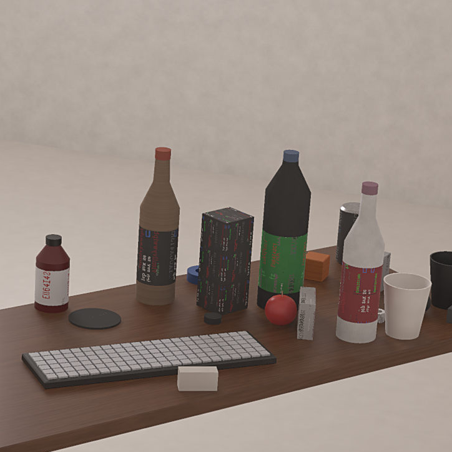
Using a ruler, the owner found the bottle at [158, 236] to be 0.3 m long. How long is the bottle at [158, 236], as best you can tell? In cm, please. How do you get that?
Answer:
Real size = 30.0 cm (from the question)
So the length is 30.0 cm.
